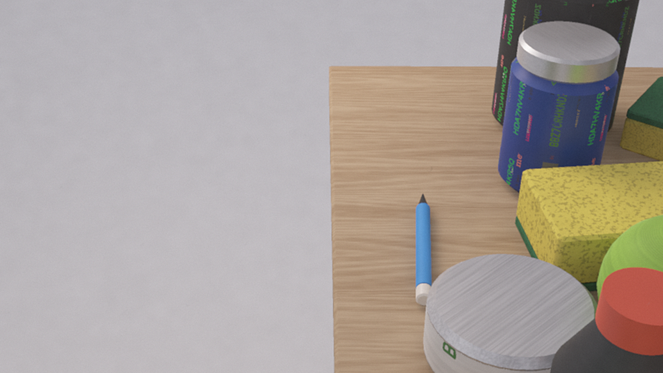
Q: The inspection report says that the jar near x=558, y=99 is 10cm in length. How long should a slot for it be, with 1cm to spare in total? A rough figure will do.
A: 11cm.
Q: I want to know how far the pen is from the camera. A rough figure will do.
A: 57cm.
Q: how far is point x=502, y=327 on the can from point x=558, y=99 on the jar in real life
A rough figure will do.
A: 19cm.
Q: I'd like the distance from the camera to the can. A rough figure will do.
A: 47cm.
